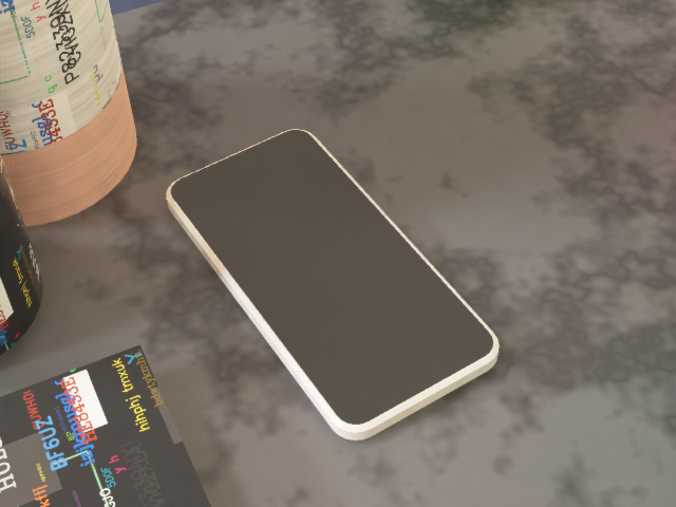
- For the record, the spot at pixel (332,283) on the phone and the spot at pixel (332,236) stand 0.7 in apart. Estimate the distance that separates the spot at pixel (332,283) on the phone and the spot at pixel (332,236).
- It comes to 0.7 in.
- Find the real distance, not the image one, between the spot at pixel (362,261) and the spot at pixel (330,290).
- 0.6 in
